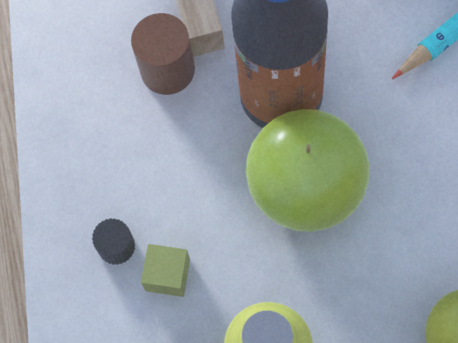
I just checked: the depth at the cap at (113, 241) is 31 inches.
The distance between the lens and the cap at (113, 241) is 31 inches.
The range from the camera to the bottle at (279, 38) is 27 inches.
